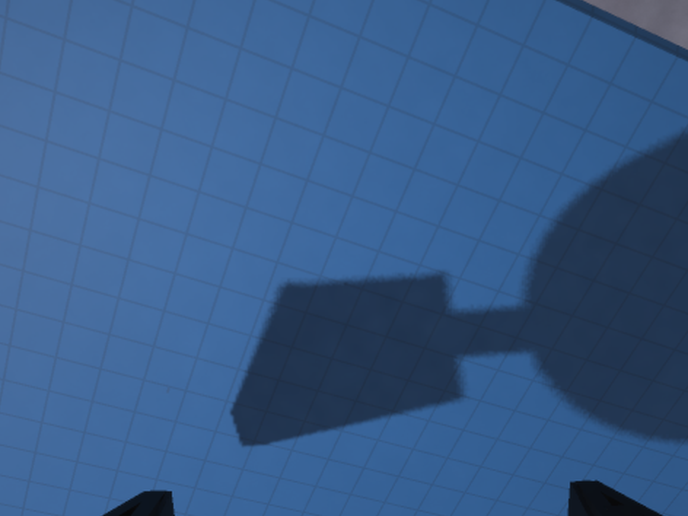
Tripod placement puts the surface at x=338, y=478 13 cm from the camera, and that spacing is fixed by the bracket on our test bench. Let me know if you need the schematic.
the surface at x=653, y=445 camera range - 12.9 cm
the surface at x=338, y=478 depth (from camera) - 13 cm
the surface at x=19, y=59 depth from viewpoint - 9.2 cm
